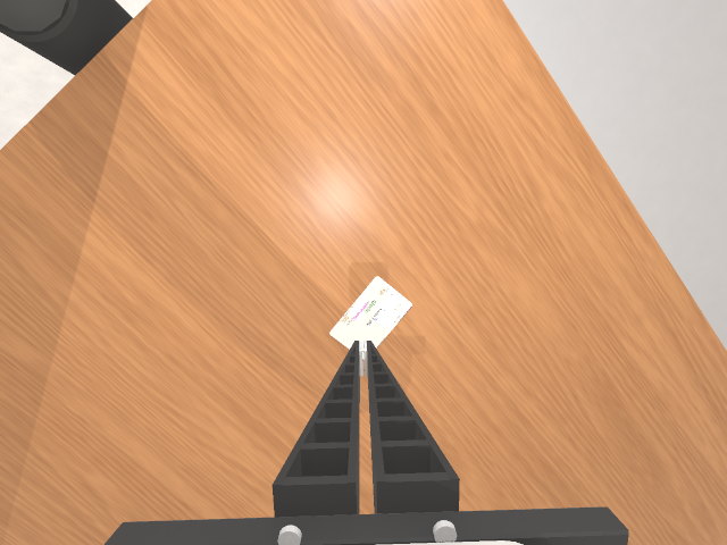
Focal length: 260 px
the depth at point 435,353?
approximately 30.2 cm
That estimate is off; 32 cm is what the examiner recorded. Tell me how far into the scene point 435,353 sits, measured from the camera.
32 cm
